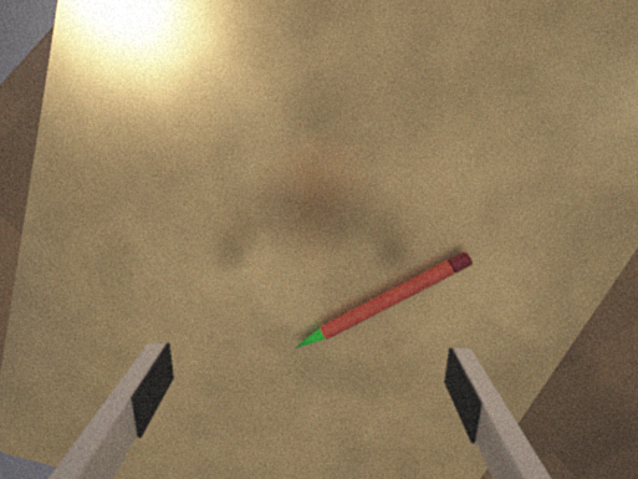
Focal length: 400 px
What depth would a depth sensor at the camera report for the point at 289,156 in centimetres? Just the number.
17.6
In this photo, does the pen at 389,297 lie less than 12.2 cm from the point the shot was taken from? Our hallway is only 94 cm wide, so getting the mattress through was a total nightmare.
no
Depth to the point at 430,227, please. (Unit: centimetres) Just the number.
18.6
